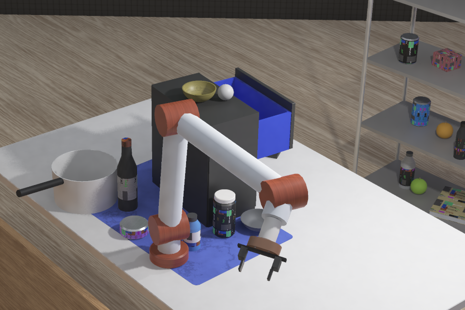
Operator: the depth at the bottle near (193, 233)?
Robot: 3.08 metres.
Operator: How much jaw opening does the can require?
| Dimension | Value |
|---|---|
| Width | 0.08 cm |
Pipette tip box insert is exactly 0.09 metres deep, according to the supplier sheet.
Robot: It looks closer to 0.08 metres, so I'd double-check that 0.08 cm.
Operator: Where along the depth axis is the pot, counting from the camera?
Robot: 3.23 metres.
